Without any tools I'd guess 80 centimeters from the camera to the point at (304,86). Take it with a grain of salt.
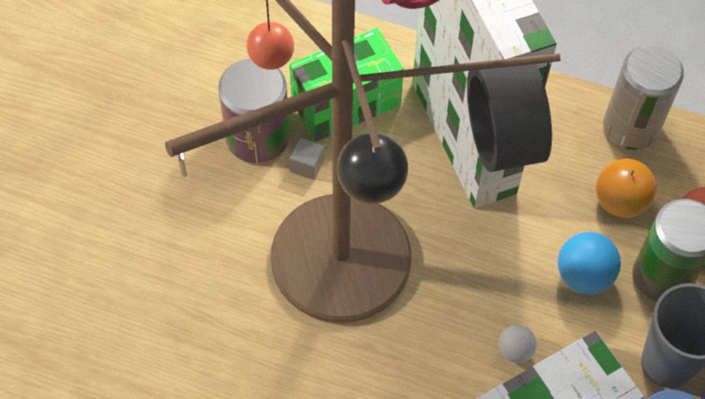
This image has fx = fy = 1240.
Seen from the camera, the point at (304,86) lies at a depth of 137.3 centimeters.
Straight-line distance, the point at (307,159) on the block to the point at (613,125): 35 centimeters.
